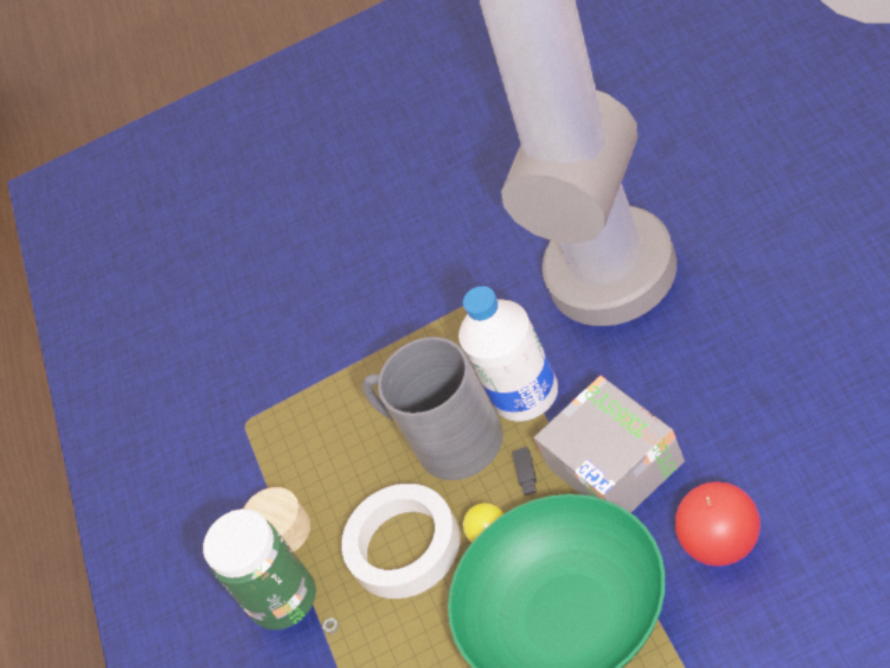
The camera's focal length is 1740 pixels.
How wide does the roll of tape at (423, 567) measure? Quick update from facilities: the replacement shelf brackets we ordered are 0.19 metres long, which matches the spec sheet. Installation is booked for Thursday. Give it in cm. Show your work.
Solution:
Distance from the camera ≈ 160.7 cm
Edge pixels: (353, 572), (448, 509)
Apparent size = √((448 − 353)² + (572 − 509)²) = 114 px
Actual size = distance from the camera × apparent size / focal length = 160.7 × 114 / 1740 = 10.5 cm
